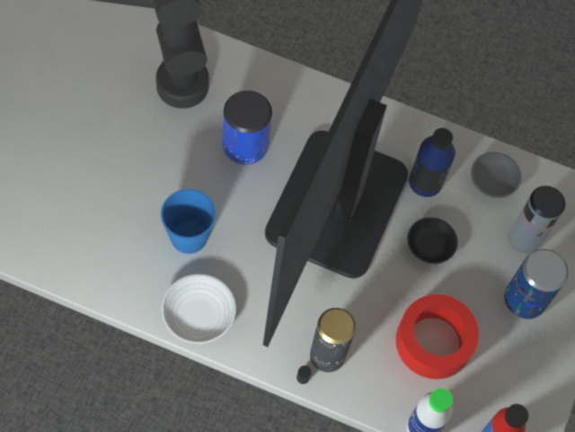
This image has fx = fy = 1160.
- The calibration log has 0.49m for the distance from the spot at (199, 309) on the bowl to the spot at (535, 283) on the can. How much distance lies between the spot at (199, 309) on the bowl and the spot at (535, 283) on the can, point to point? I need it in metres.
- 0.49m
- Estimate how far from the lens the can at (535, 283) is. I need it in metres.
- 1.64m
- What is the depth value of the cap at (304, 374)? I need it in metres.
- 1.65m
